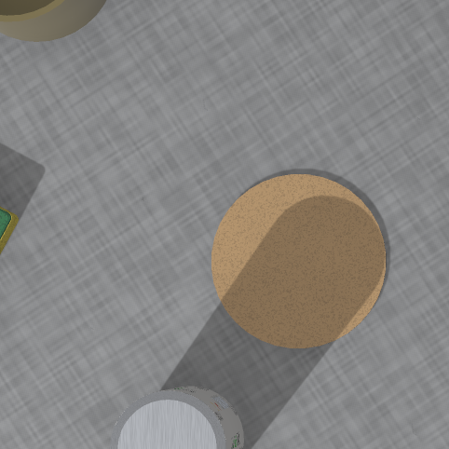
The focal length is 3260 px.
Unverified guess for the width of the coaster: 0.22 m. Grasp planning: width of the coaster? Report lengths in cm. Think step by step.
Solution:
Depth ~ 162.2 cm
Endpoints: (211, 261), (385, 261)
Apparent size = 385 - 211 = 174 px
Real size = depth * apparent size / focal length = 162.2 * 174 / 3260 = 8.7 cm
